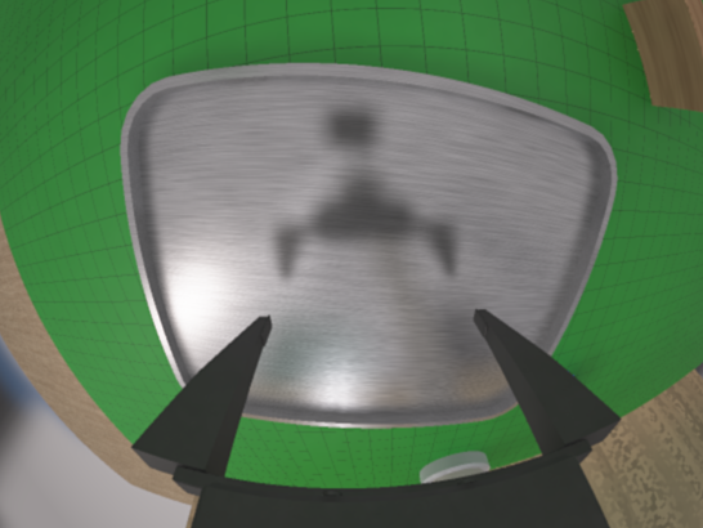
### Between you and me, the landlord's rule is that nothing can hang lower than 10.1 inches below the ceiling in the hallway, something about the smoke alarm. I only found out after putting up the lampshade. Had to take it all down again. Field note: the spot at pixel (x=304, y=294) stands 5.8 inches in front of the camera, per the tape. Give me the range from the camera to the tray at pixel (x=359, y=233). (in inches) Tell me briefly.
The tray at pixel (x=359, y=233) is at a depth of 5.2 inches.

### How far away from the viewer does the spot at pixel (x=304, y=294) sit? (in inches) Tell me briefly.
The range from the camera to the spot at pixel (x=304, y=294) is 5.8 inches.

